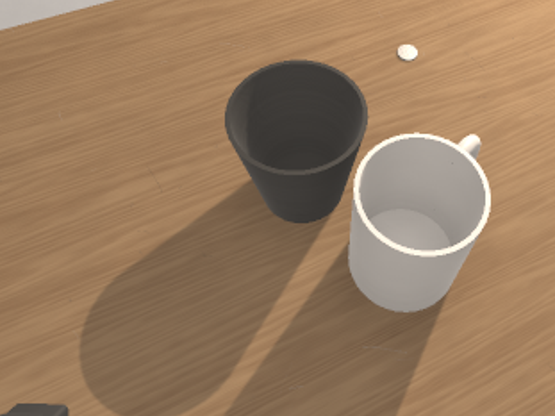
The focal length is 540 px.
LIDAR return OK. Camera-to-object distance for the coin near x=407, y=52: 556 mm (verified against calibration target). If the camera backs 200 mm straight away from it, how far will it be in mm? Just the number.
756
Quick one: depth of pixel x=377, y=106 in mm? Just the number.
531
